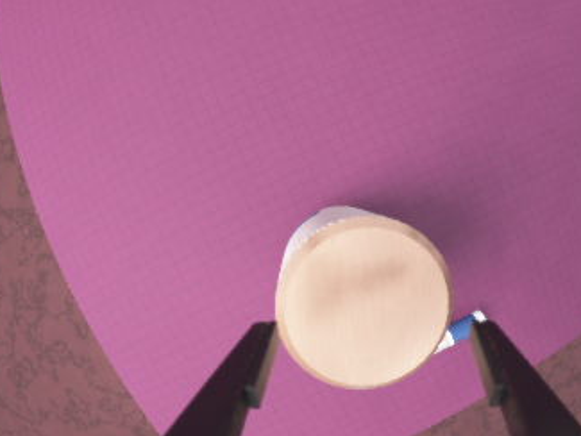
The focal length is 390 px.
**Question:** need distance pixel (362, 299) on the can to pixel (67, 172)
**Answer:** about 0.231 metres

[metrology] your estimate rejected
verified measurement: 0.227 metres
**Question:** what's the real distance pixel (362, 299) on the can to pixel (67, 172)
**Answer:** 0.227 metres

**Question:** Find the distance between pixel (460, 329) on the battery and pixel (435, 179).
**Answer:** about 0.104 metres

